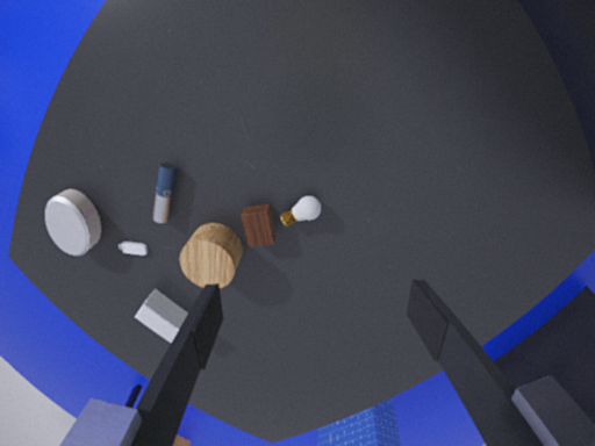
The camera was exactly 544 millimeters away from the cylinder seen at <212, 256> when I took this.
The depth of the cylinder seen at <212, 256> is 544 millimeters.
